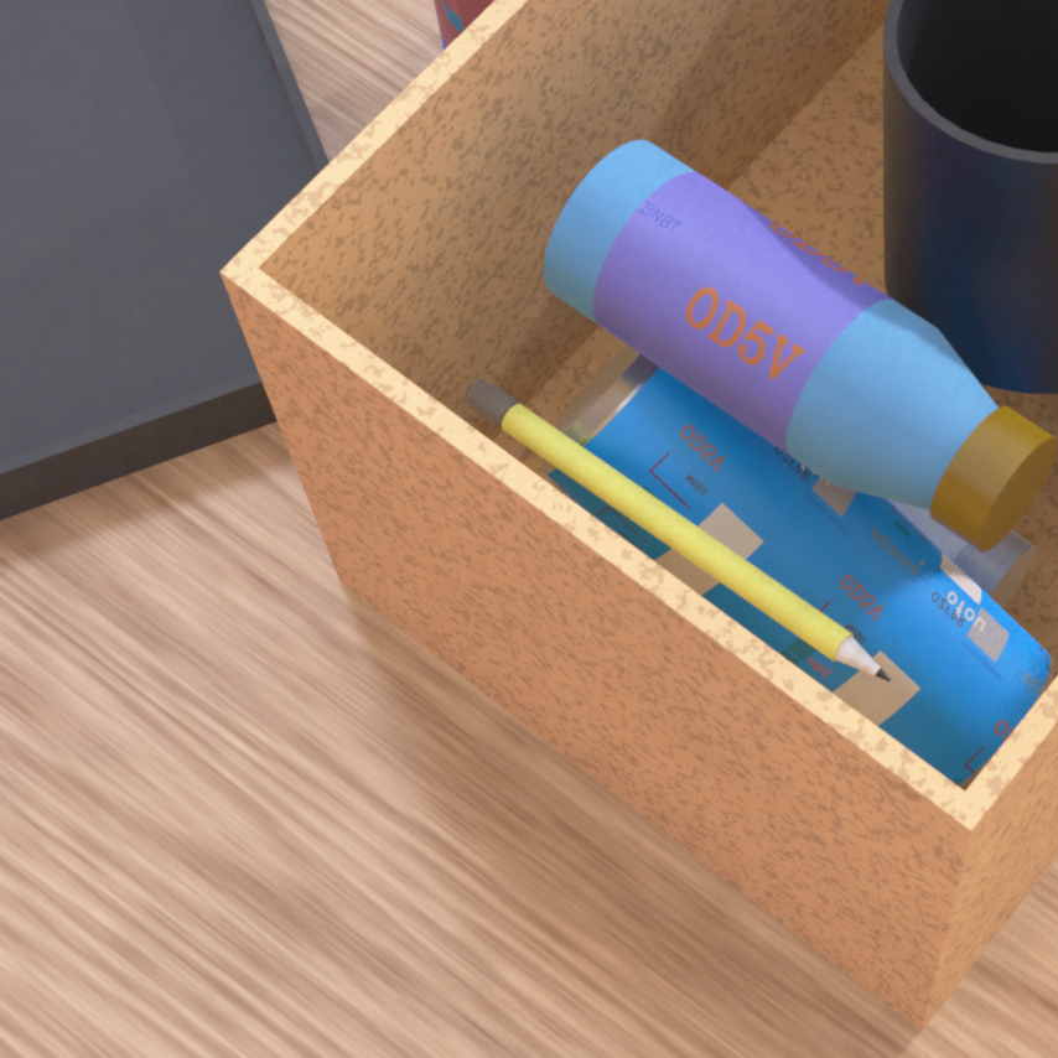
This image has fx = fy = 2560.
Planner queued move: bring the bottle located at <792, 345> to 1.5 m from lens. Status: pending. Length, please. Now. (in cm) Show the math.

Depth ≈ 57.3 cm
Edges: (571, 197), (1031, 504)
Apparent size = √((1031 − 571)² + (504 − 197)²) = 553 px
Real size = depth × apparent size / focal length = 57.3 × 553 / 2560 = 12.4 cm
